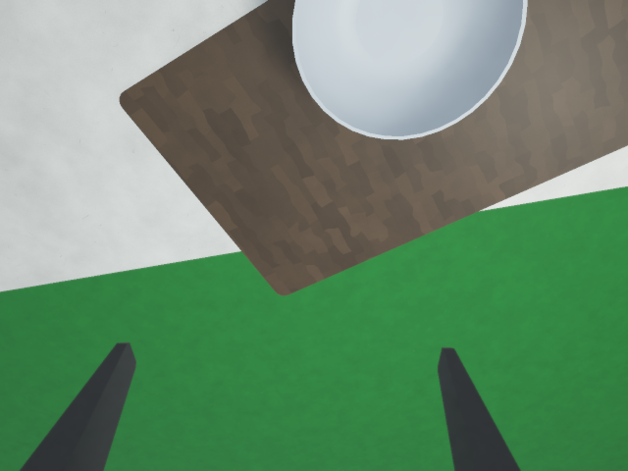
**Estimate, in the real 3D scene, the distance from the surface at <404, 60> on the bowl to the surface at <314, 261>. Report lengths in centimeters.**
about 23 cm

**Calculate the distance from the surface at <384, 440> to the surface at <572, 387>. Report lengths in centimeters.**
about 84 cm

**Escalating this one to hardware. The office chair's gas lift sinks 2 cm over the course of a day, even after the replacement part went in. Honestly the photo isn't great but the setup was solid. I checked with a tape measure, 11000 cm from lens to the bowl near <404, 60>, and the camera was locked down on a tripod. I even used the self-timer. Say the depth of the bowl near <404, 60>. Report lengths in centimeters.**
It looks closer to 41 cm, so I'd double-check that 11000 cm.

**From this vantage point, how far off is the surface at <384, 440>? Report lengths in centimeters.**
about 227 cm

